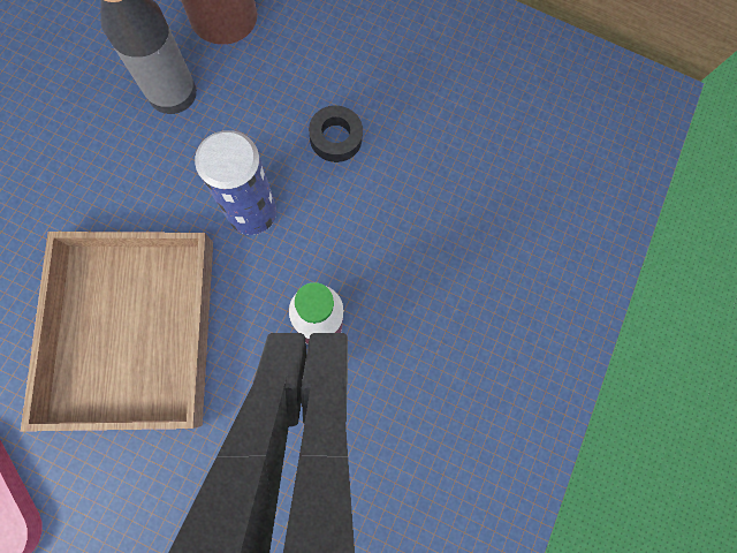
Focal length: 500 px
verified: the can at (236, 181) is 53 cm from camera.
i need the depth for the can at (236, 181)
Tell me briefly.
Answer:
From what you told me, 53 cm.
